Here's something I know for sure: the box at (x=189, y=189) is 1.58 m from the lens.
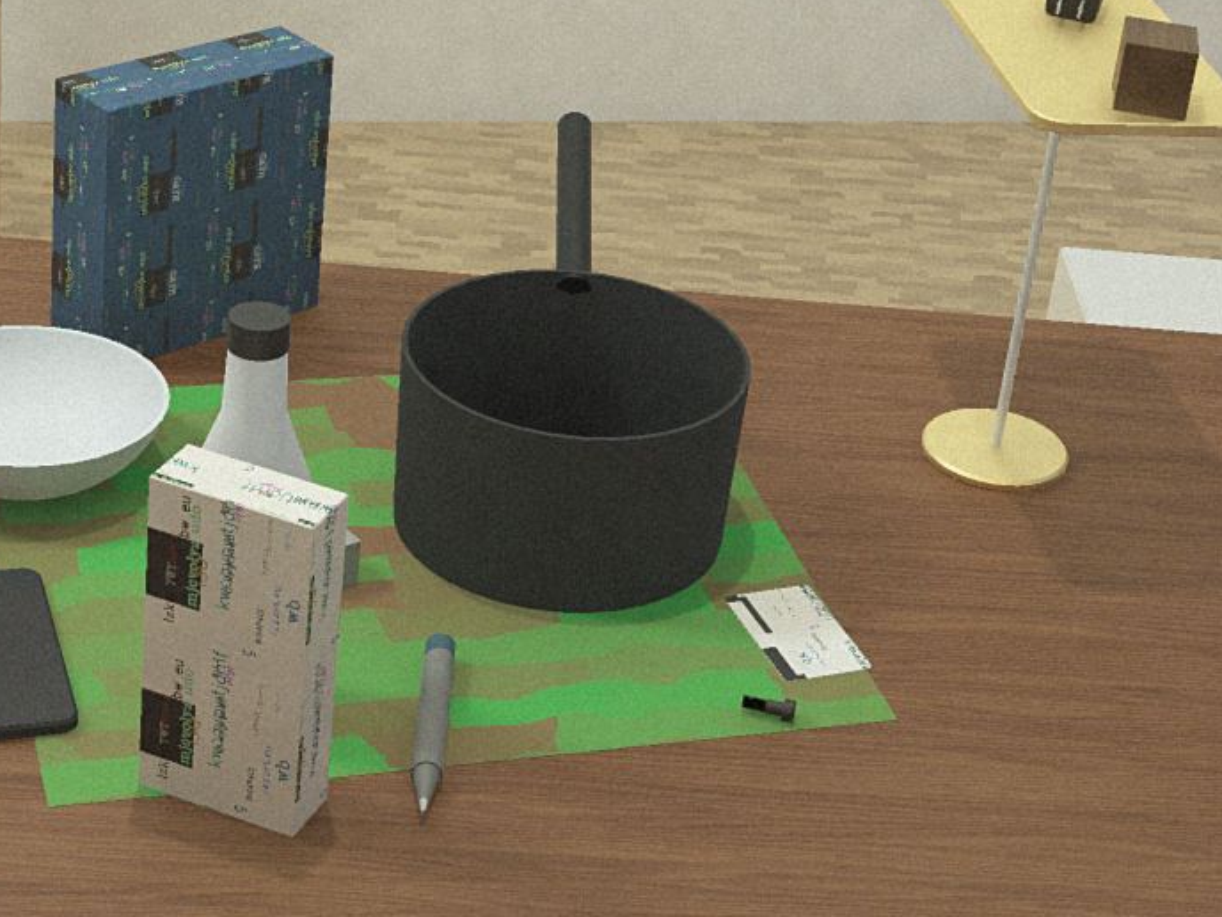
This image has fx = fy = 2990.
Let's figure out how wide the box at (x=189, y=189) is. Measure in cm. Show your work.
Depth ≈ 158.0 cm (your figure)
Edges: (54, 189), (324, 194)
Span in the image = √((324 - 54)² + (194 - 189)²) = 270 px
Actual span = depth · span in the image / focal length = 158.0 · 270 / 2990 = 14.3 cm
